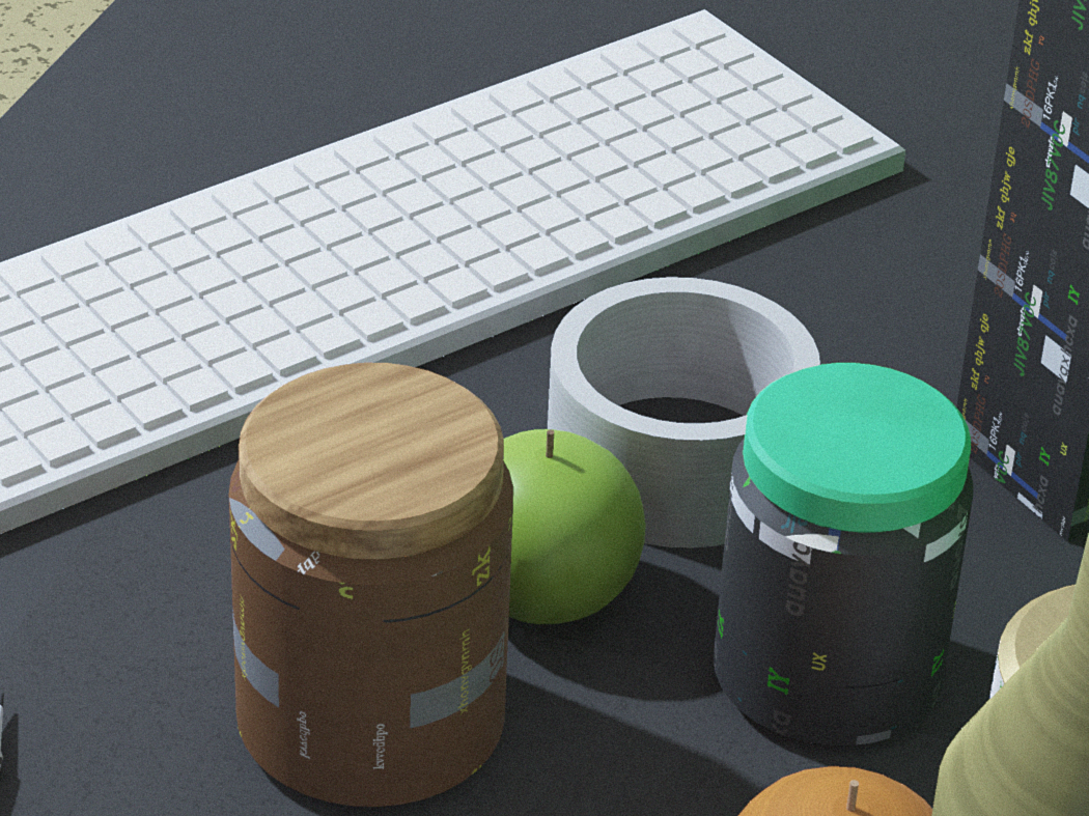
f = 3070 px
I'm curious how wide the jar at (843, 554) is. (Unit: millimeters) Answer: 73
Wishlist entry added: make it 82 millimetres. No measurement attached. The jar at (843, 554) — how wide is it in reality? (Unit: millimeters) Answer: 73
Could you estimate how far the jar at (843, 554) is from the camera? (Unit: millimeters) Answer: 929
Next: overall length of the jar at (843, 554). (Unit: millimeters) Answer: 122
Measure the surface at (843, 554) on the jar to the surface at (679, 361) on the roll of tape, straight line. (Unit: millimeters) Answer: 202
